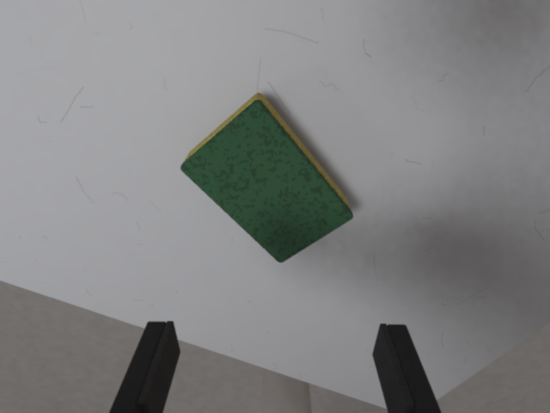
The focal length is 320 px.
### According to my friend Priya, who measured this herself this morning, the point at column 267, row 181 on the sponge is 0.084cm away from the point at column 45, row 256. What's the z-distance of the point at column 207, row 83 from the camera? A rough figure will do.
about 20cm

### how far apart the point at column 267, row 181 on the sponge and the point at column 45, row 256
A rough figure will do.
Roughly 20cm. The 0.084cm figure must have the wrong number or unit.

